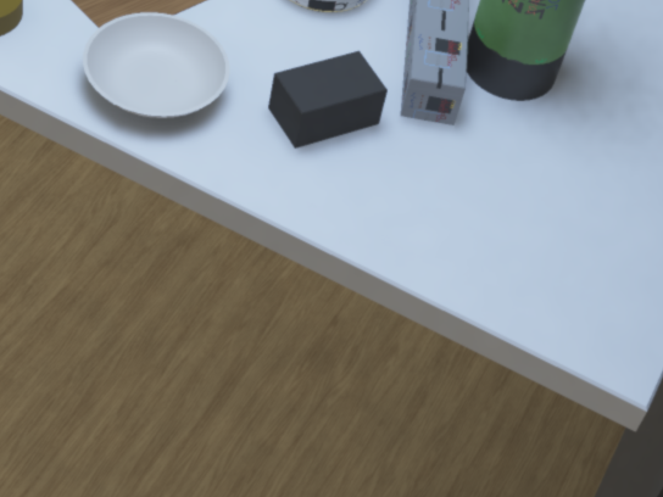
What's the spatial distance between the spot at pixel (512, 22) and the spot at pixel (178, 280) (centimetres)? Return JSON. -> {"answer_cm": 112.2}
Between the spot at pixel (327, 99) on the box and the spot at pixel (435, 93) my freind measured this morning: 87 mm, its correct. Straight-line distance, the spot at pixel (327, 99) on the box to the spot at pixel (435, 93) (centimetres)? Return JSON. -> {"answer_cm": 8.7}
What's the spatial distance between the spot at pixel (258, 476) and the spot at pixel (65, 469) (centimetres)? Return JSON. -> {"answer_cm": 24.5}
